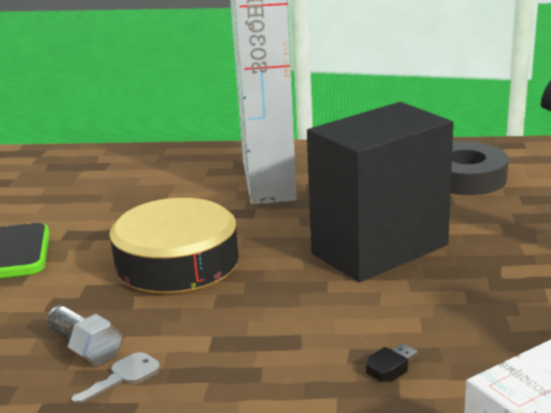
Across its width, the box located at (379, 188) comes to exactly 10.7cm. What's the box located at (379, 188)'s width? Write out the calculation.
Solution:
Real size = 10.7 cm (given)
So the width is 10.7 cm.
